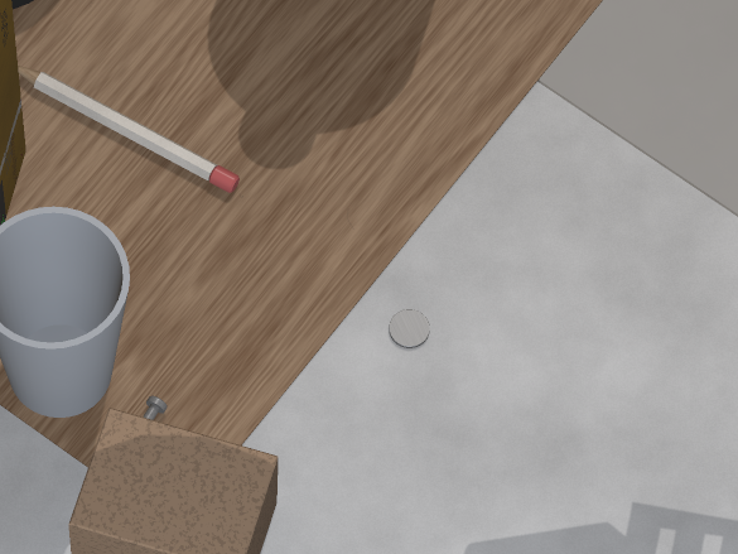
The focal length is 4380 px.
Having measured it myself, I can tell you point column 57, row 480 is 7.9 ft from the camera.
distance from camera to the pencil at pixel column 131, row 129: 8.1 ft.
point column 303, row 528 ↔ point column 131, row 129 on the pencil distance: 0.8 ft.
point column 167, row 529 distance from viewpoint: 7.6 ft.
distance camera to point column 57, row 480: 7.9 ft.
